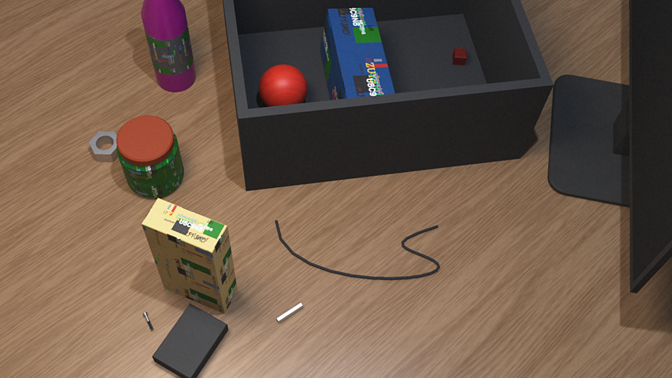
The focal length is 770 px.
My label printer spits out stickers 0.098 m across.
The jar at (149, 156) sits 0.98 m from the camera.
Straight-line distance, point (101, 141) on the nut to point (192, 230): 0.33 m.
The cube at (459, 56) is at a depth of 1.19 m.
